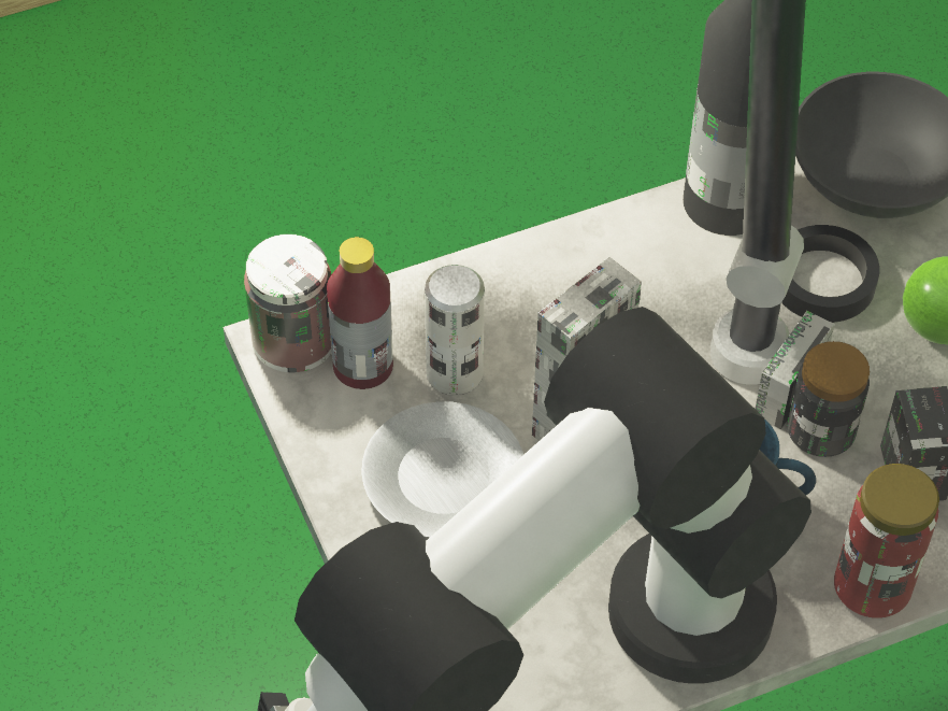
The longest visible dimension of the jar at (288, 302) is 0.13 m.
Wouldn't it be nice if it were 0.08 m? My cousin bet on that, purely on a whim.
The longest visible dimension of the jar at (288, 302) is 0.13 m.
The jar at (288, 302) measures 0.07 m across.
